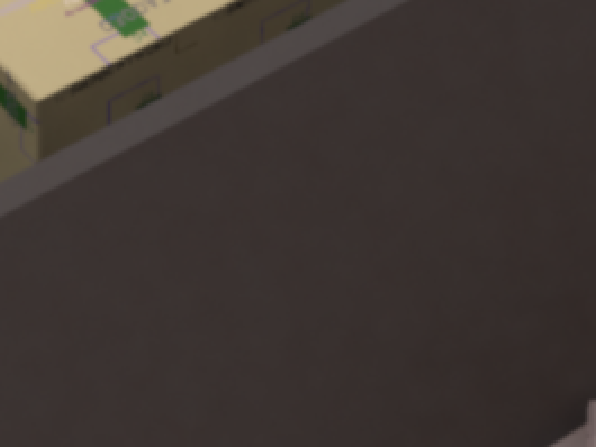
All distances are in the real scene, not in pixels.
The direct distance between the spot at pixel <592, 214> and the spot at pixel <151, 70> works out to 12.1 cm.
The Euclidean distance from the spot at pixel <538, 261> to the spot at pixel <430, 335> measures 3.5 cm.
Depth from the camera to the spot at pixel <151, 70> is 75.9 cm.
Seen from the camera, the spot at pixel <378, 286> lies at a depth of 68.3 cm.
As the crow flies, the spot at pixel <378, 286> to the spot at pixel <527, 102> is 5.5 cm.
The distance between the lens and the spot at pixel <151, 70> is 75.9 cm.
